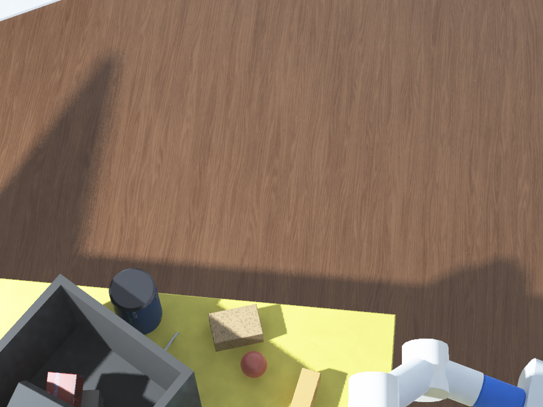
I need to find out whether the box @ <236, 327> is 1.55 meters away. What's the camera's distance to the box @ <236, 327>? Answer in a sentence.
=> The scene depth at the box @ <236, 327> is 1.9 meters.
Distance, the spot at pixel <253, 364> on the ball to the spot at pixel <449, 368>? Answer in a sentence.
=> The 3D distance between the spot at pixel <253, 364> on the ball and the spot at pixel <449, 368> comes to 0.44 meters.
